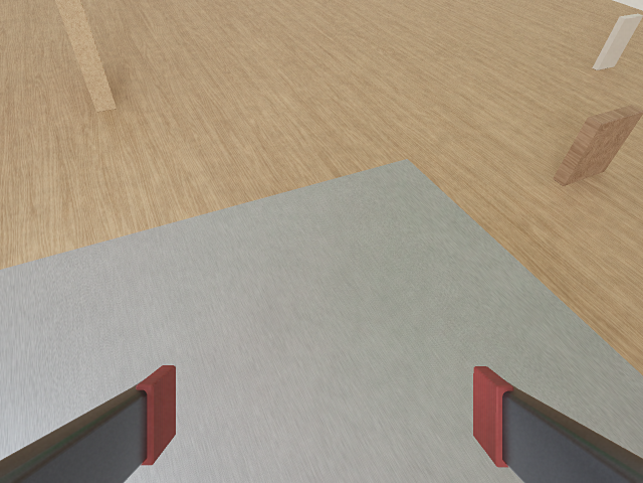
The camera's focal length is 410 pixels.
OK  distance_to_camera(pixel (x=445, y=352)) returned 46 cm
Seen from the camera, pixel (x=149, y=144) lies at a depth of 170 cm.
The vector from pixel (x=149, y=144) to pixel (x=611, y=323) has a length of 178 cm.
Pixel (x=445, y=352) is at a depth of 46 cm.
